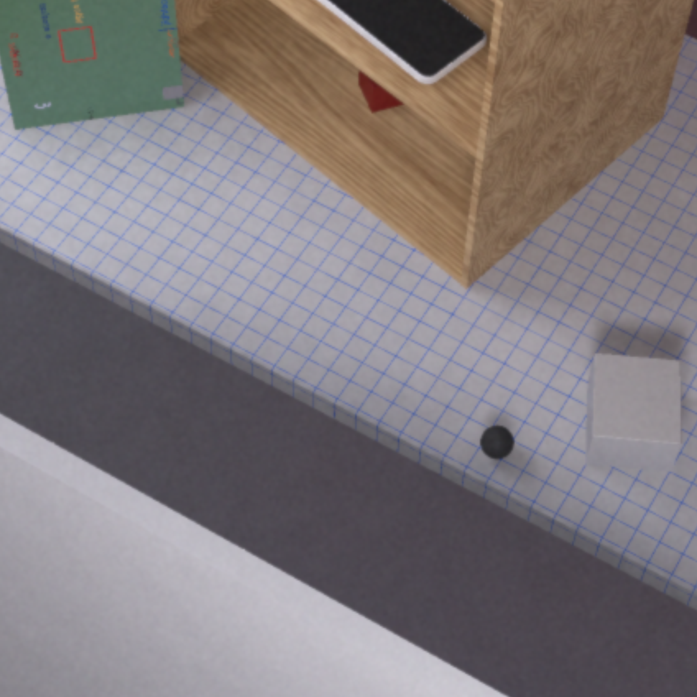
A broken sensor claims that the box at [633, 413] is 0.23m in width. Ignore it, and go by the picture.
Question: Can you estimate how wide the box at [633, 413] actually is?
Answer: roughly 0.08m

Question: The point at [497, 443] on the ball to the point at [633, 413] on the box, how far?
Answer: roughly 0.11m

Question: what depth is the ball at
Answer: roughly 1.5m

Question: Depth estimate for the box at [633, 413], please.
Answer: roughly 1.5m

